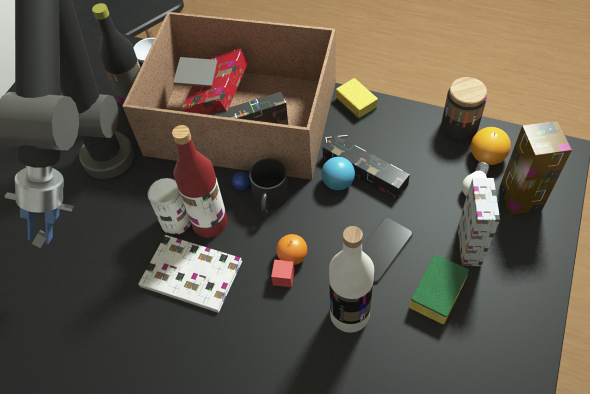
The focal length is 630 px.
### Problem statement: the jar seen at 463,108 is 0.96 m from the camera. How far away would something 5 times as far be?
4.8 m

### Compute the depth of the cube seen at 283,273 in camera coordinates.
0.88 m

